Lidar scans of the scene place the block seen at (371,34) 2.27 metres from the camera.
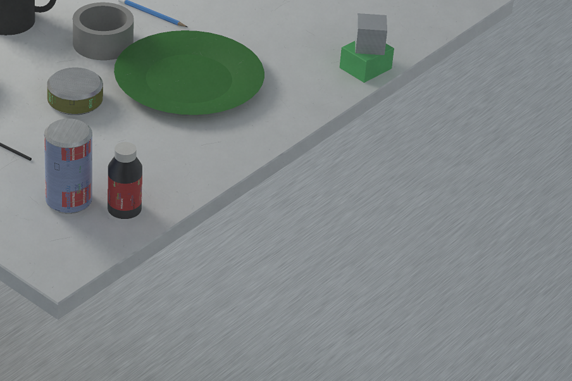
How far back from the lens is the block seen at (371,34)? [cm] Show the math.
Distance from the camera ≈ 227.0 cm (given)
No estimate is needed, so the answer is 227.0 cm.
